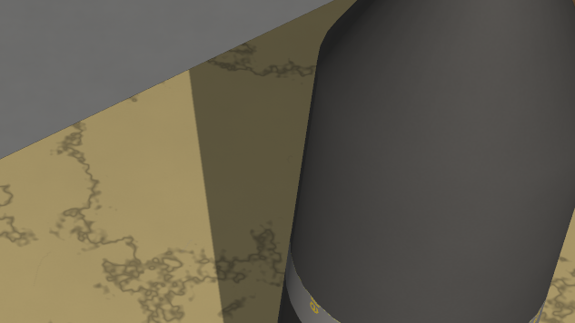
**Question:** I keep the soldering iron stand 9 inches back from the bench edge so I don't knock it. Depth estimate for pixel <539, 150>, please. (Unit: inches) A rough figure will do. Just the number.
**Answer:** 19

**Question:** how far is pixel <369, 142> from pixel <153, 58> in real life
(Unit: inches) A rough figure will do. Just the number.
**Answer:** 71

